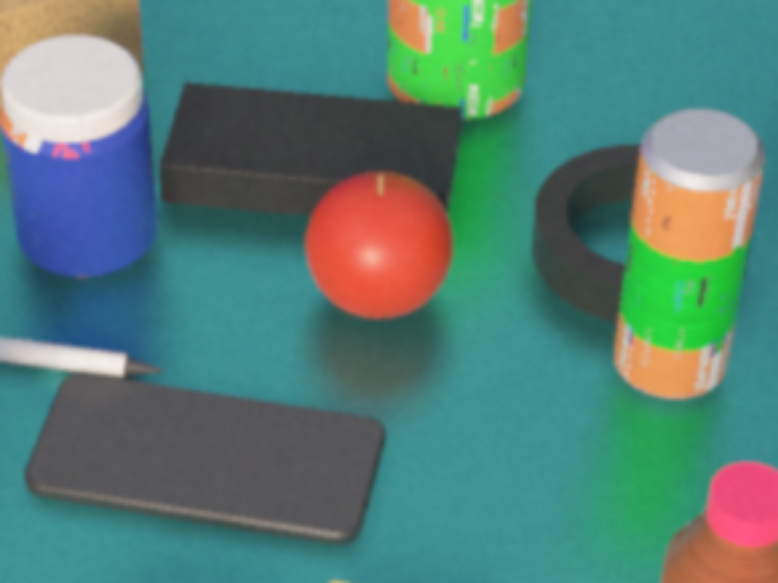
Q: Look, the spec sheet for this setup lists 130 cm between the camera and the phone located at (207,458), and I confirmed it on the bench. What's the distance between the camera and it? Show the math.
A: Distance from the camera = 130.0 cm, as given
Answer: 130.0 cm
